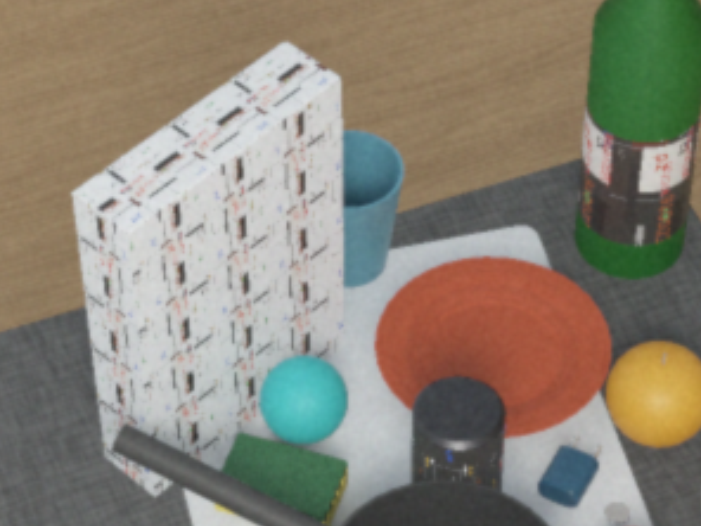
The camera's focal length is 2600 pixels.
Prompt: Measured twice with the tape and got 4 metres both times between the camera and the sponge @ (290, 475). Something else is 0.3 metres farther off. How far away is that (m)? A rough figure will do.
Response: 4.3

